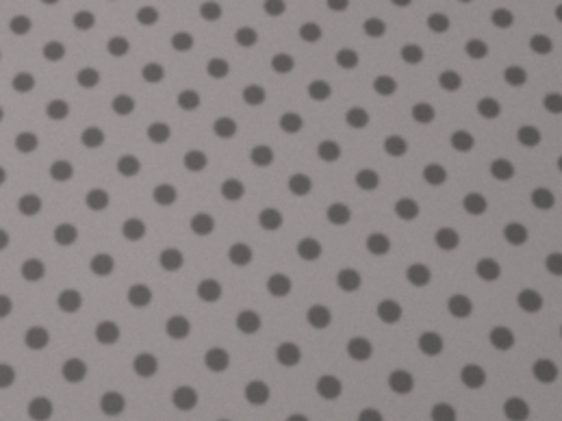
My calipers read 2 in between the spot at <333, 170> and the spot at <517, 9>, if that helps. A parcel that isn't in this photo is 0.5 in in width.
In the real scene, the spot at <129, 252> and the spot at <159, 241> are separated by 0.2 in, point to point.
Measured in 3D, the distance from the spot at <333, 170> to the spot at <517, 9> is 2 in.
